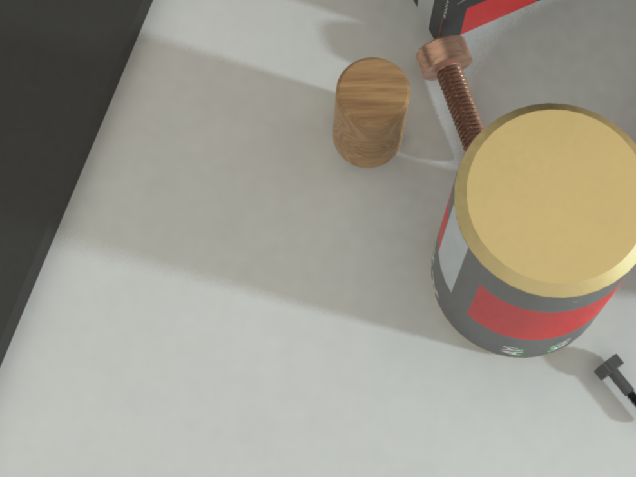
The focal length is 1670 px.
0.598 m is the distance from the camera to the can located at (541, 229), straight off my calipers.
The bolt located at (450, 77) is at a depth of 0.715 m.
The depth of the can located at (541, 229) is 0.598 m.
